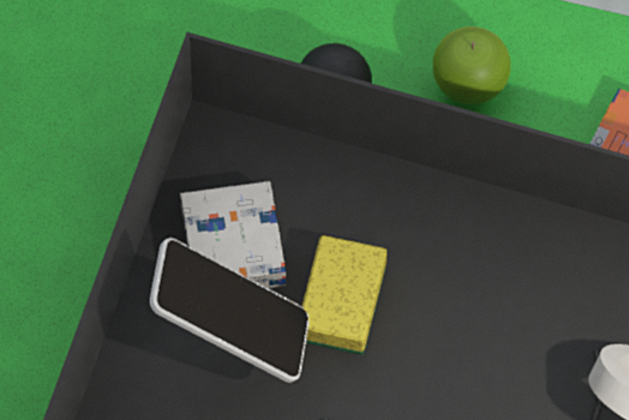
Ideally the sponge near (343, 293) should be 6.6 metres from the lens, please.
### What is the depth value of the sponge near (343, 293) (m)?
4.19

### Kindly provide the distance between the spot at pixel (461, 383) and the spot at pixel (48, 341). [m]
0.35

